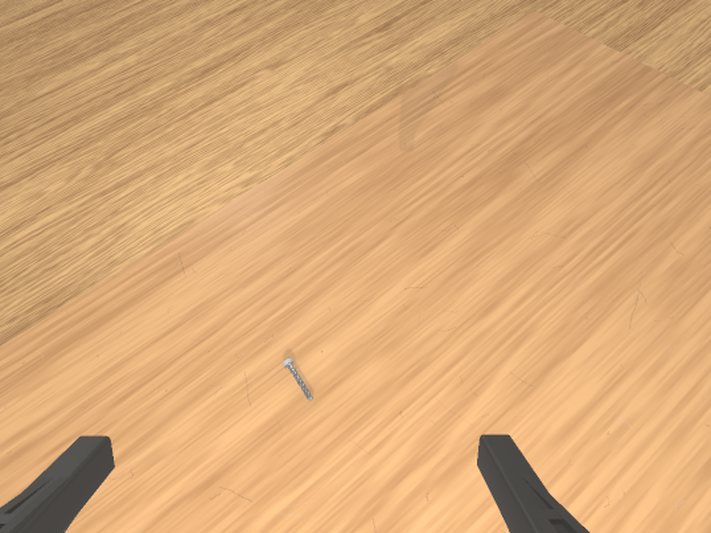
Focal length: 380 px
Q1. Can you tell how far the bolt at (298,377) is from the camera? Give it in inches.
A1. Depth: 10 inches.

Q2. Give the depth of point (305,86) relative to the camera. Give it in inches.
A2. It's about 68 inches away.

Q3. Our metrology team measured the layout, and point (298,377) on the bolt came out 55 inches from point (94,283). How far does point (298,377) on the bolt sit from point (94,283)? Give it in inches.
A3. I get 55 inches.

